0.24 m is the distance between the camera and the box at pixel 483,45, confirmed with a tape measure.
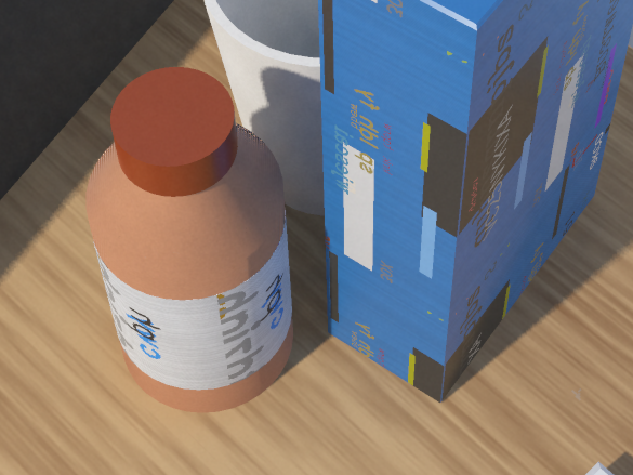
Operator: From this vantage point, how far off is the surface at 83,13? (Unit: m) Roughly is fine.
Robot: That's 0.37 m.
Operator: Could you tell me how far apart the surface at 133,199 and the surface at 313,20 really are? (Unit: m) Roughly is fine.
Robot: Straight line: 0.09 m.
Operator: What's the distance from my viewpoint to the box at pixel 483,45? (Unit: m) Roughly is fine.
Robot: It's 0.24 m.
